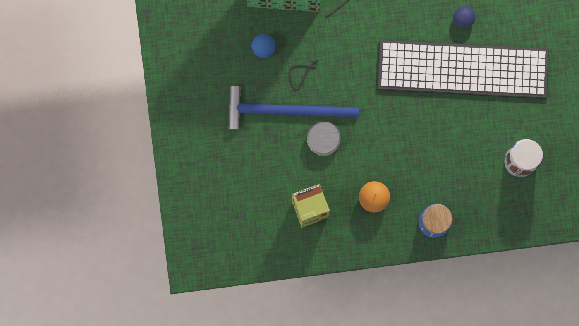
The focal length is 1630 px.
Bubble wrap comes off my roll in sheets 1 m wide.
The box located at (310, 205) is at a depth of 3.95 m.
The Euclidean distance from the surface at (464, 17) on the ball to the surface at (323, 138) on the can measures 0.47 m.
